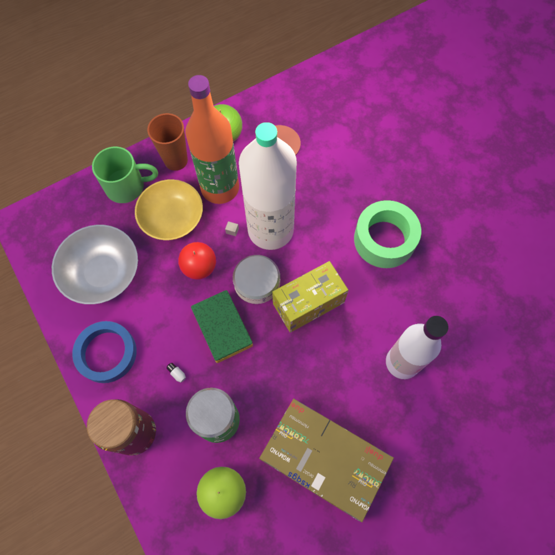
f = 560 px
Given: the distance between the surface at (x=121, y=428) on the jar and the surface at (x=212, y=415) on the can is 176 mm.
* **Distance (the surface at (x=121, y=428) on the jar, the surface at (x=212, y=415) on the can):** 176 mm
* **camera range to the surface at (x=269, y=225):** 1267 mm
